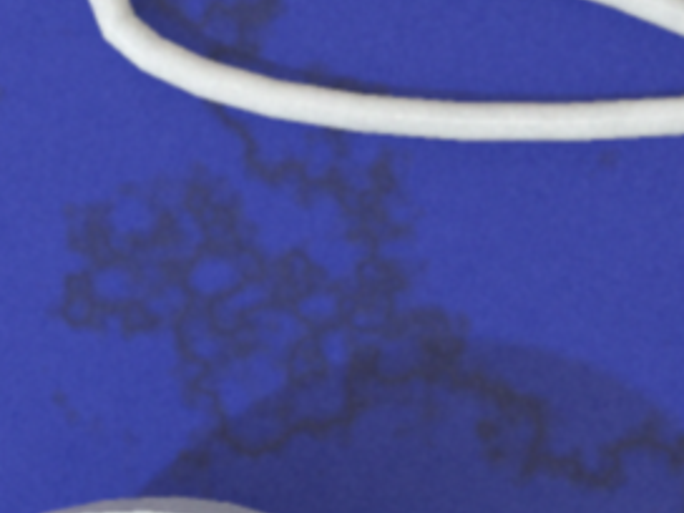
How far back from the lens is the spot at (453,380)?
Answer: 203 mm
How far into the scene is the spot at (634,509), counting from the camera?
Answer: 203 mm
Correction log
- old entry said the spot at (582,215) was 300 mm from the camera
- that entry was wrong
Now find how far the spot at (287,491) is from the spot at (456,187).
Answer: 55 mm
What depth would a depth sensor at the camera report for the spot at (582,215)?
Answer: 196 mm
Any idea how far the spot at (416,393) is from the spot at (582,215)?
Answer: 38 mm
